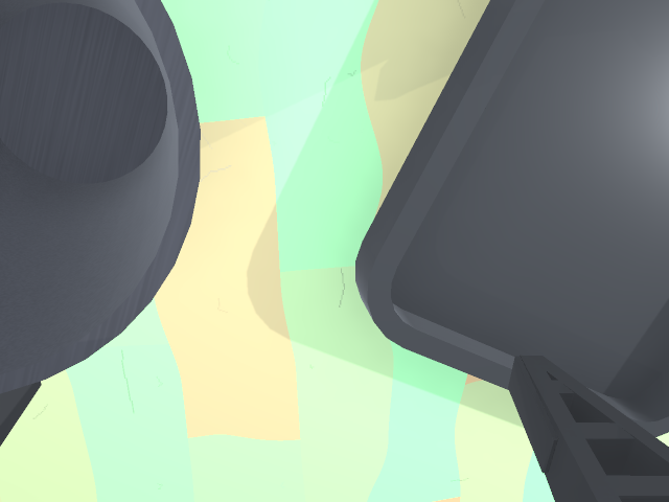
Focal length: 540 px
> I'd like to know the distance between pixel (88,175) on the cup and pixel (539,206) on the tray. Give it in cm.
approximately 14.8 centimetres
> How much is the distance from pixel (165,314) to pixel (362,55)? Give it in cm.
approximately 10.5 centimetres
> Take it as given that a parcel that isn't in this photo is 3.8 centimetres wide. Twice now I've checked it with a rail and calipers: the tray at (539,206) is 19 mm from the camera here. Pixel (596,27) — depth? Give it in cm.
approximately 17.4 centimetres
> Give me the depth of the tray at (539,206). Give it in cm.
19 mm can't be right. It looks like about 19 centimetres.
